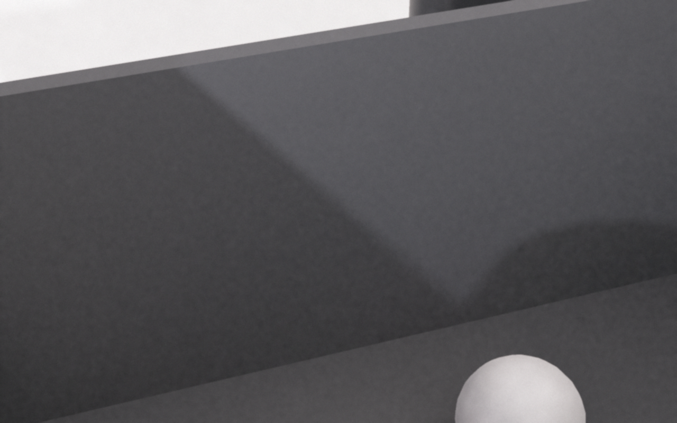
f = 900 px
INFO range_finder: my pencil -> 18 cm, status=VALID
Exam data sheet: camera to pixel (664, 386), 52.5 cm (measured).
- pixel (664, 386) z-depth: 52.5 cm
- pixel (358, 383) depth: 52.9 cm
